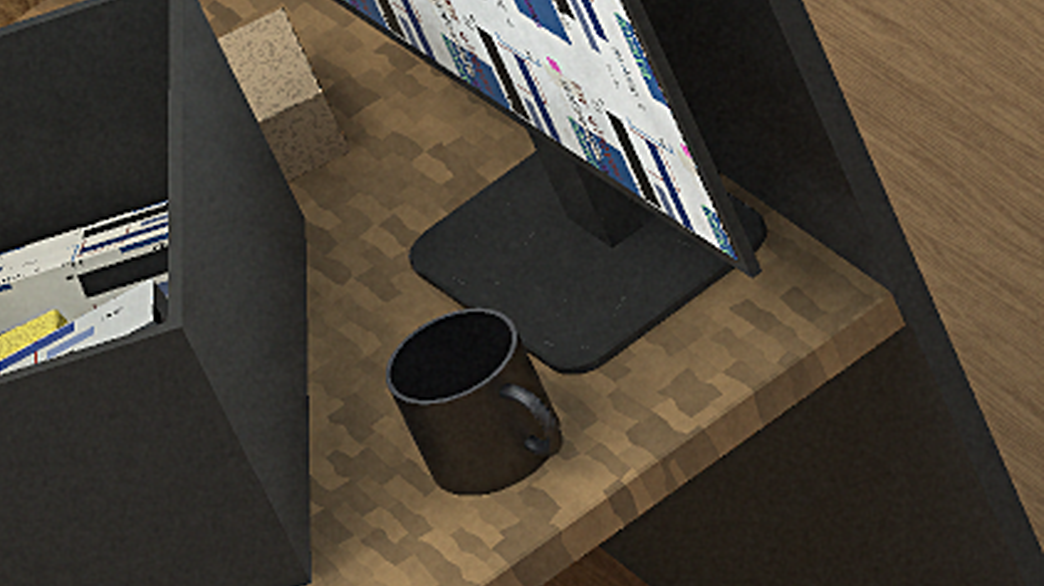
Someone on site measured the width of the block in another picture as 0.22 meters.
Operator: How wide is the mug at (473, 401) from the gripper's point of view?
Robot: roughly 0.08 meters
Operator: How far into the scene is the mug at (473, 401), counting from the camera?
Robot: roughly 5.29 meters
